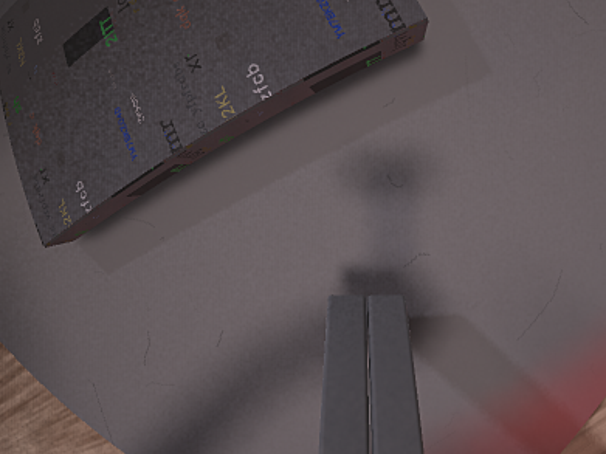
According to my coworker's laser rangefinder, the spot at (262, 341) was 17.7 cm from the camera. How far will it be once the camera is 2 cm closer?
15.7 cm.
